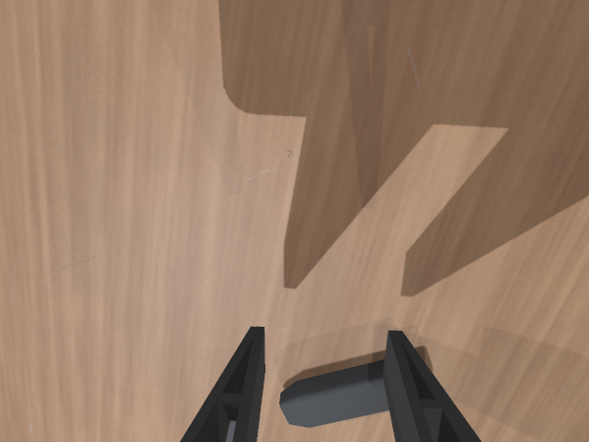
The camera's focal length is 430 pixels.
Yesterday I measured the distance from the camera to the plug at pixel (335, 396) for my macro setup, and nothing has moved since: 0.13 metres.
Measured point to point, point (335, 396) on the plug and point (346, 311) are 0.026 metres apart.
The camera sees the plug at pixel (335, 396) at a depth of 0.13 metres.
